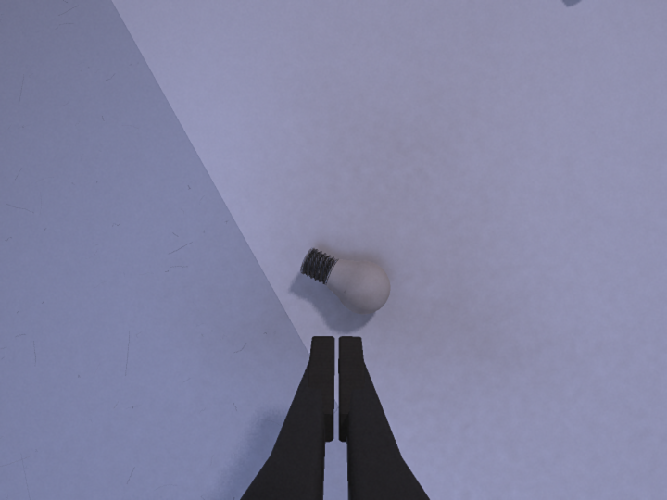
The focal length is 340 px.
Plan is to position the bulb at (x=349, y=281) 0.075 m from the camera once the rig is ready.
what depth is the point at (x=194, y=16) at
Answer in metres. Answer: 0.207 m
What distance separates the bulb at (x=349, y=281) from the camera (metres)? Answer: 0.145 m
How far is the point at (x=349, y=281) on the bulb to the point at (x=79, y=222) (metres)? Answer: 0.16 m
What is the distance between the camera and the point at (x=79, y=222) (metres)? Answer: 0.192 m
